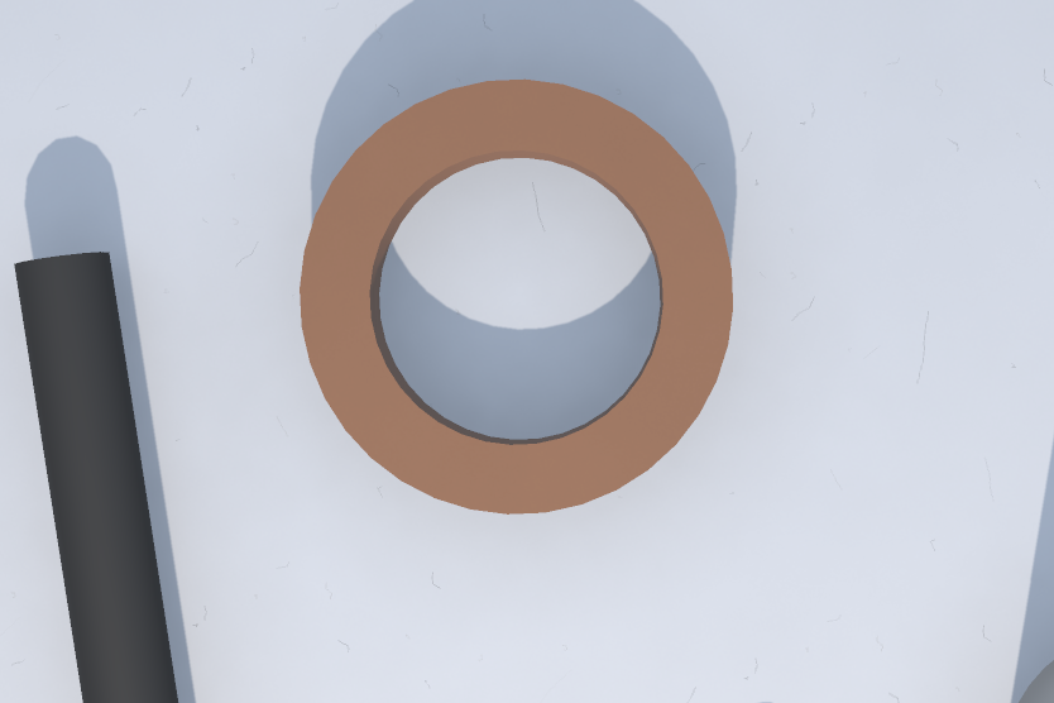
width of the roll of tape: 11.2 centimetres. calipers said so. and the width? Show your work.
Physical size ≈ 11.2 cm, as given
So the width is 11.2 cm.
